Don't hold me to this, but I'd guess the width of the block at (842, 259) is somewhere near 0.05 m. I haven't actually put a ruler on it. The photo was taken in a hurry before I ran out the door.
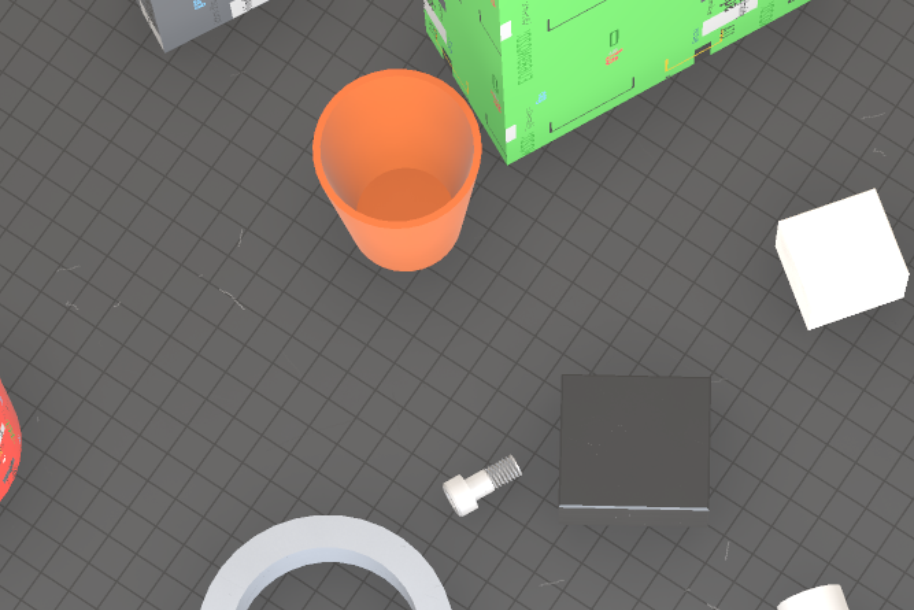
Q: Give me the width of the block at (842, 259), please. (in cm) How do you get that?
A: Depth ≈ 169.5 cm
Edge pixels: (787, 277), (895, 240)
Apparent span = √((895 - 787)² + (277 - 240)²) = 114 px
Focal length ≈ 4200 px
Real span = depth · apparent span / focal length = 169.5 · 114 / 4200 = 4.6 cm
